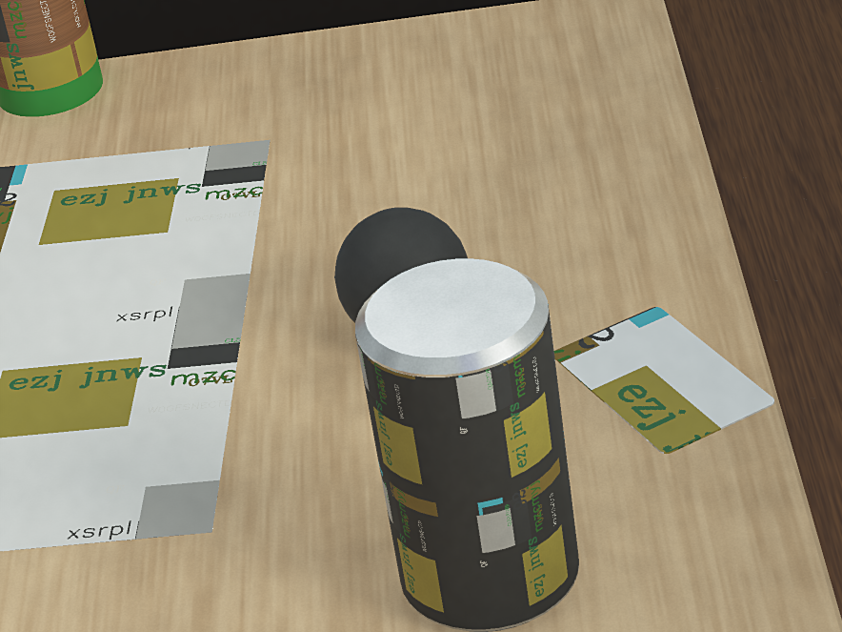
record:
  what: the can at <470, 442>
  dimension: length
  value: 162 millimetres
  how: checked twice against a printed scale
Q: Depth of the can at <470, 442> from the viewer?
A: 931 millimetres
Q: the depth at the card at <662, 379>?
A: 1130 millimetres
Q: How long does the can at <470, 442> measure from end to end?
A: 162 millimetres
